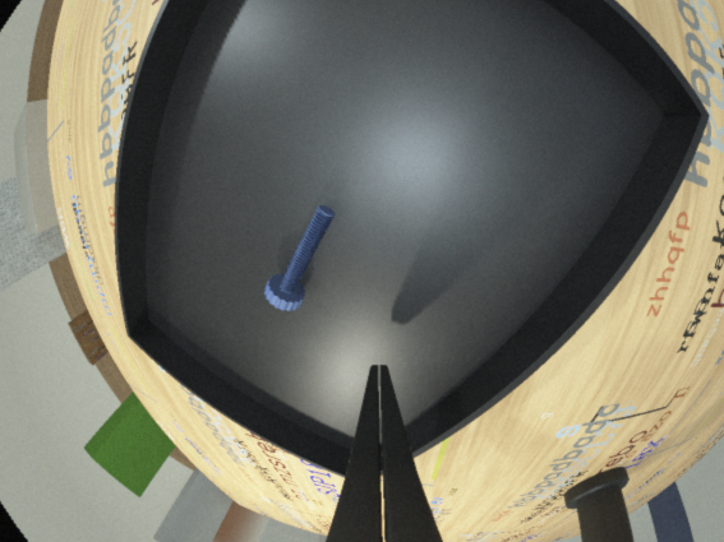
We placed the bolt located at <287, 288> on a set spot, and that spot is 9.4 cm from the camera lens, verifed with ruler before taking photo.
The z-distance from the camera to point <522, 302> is 8.6 cm.
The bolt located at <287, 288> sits 9.4 cm from the camera.
